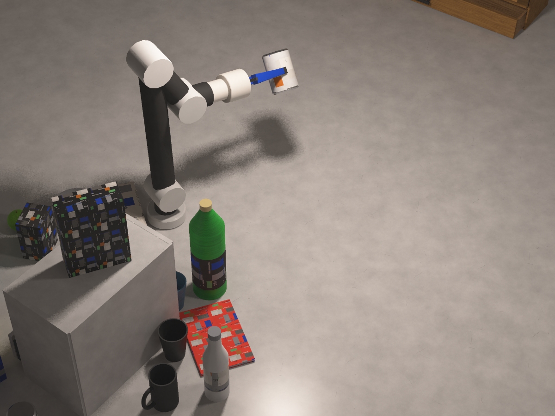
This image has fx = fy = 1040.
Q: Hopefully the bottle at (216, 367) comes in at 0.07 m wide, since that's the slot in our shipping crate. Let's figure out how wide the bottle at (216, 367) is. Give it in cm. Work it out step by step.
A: Depth ≈ 238.3 cm
Edges: (203, 364), (228, 363)
Size in pixels = √((228 − 203)² + (364 − 363)²) = 25 px
Actual size = depth × size in pixels / focal length = 238.3 × 25 / 1040 = 5.7 cm
